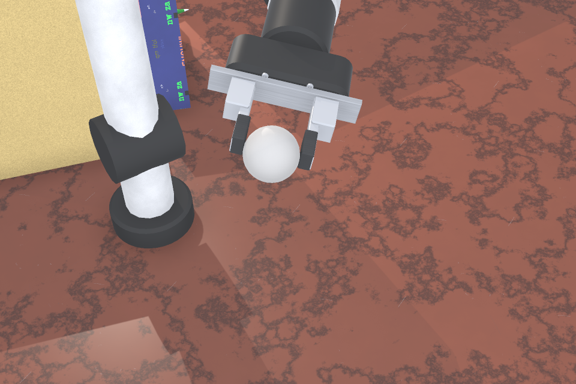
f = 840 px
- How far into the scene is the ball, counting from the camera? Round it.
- 0.56 m.
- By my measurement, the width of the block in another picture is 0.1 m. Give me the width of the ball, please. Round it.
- 0.04 m.
